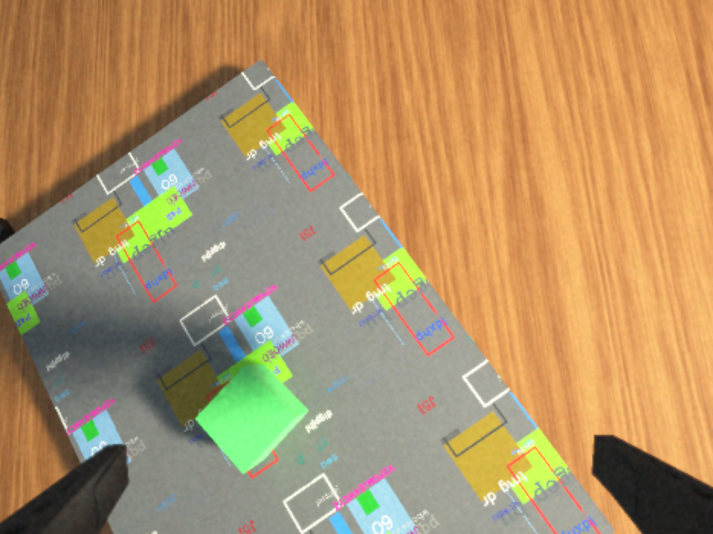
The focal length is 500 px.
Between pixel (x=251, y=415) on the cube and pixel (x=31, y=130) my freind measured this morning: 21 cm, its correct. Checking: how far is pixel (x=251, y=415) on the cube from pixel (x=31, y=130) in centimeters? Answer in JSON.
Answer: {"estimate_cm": 21}
